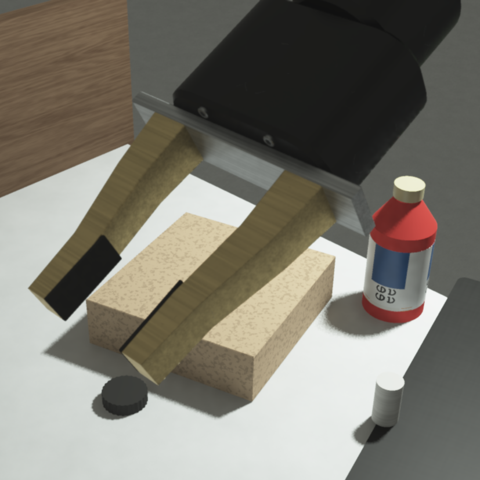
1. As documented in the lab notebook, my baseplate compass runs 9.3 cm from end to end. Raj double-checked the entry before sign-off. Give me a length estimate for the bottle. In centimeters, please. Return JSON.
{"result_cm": 15.2}
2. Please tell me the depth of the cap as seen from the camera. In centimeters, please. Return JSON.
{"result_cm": 83.7}
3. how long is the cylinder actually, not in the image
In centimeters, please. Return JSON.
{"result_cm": 5}
